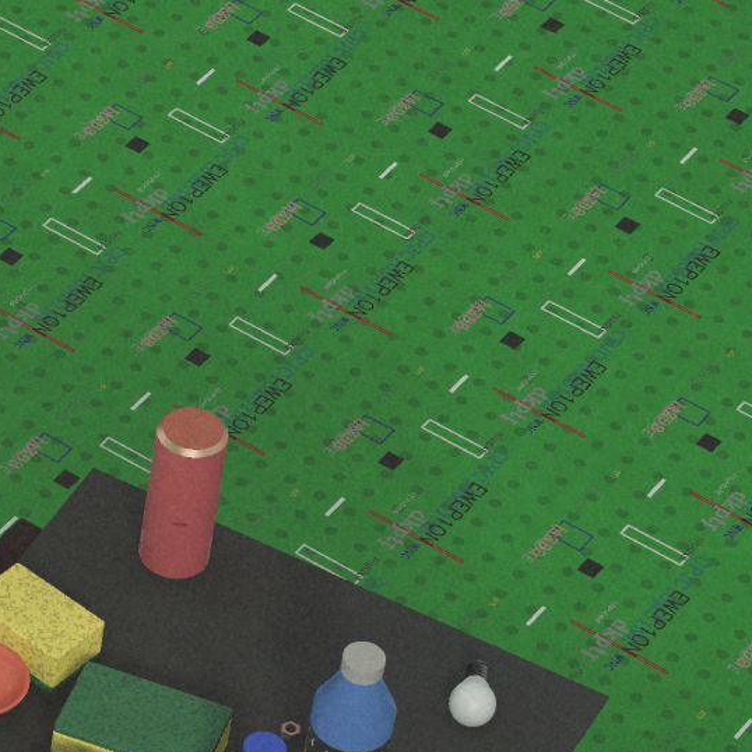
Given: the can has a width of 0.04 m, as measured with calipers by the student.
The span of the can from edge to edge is 0.04 m.
